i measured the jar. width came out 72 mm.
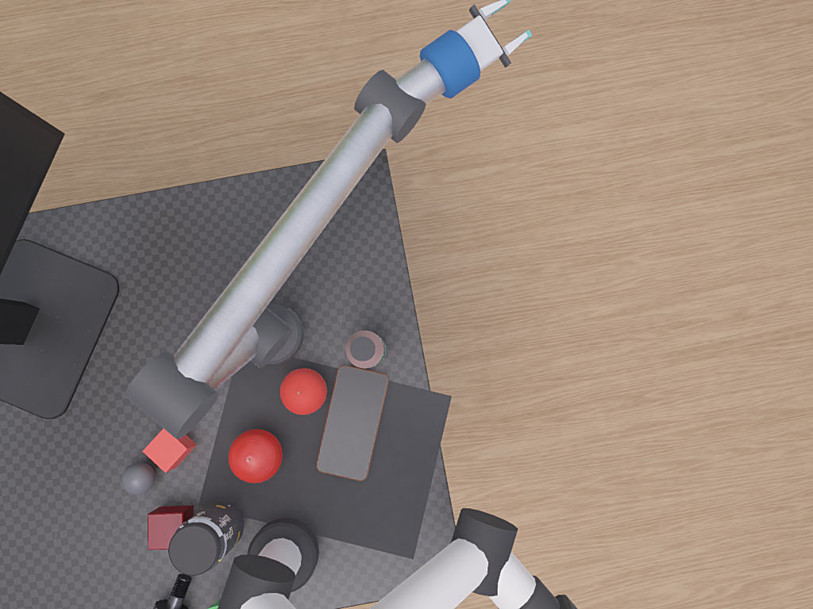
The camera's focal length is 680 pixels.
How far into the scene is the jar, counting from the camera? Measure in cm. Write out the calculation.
True span ~ 7.2 cm (from the question)
Endpoints: (188, 520), (224, 556)
Span in the image = sqrt((224 - 188)**2 + (556 - 520)**2) = 51 px
Depth = focal length * true span / span in the image = 680 * 7.2 / 51 = 96.0 cm
